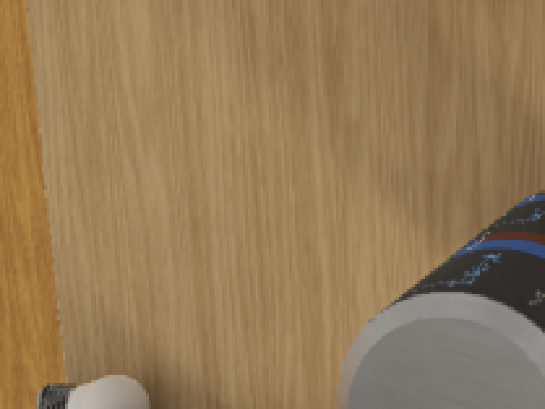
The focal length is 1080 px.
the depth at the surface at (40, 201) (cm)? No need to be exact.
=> Approximately 137 centimetres.
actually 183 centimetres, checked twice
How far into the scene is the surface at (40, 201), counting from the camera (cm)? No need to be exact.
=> 183 centimetres.
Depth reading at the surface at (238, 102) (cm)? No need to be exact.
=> Approximately 50 centimetres.
